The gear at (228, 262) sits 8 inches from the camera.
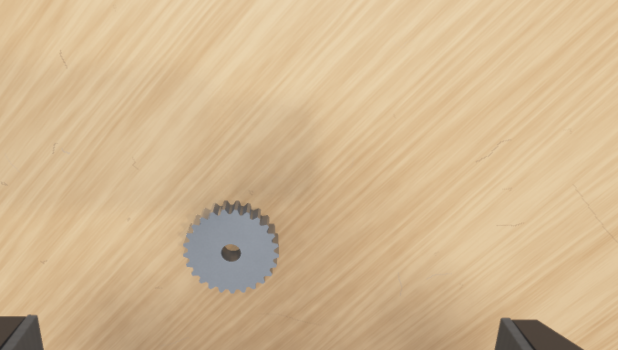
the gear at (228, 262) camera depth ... 8 inches
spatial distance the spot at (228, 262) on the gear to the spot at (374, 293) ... 3 inches
